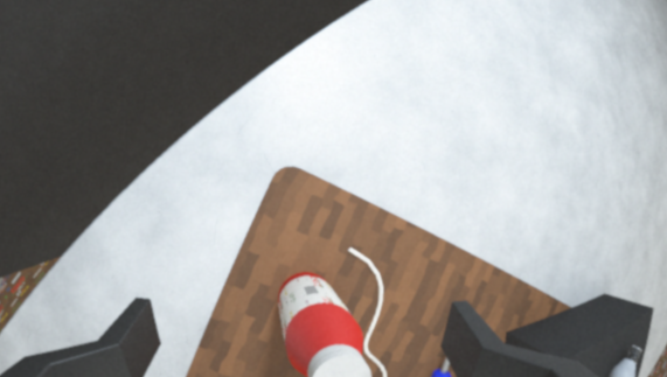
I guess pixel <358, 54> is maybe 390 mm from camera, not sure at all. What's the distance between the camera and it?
303 mm
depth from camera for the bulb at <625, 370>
245 mm
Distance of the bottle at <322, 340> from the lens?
169 mm
